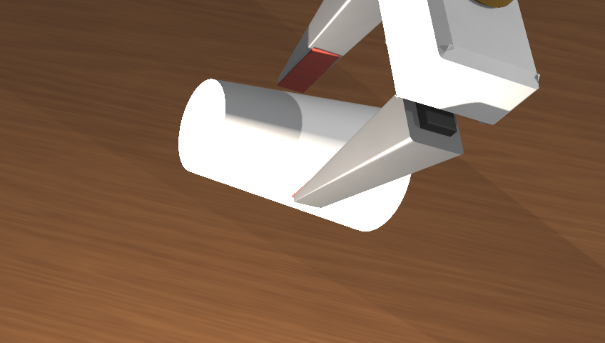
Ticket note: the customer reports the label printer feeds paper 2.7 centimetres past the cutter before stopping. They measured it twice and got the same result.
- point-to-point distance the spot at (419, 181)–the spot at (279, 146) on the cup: 59.3 centimetres
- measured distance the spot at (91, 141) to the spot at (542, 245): 47.4 centimetres
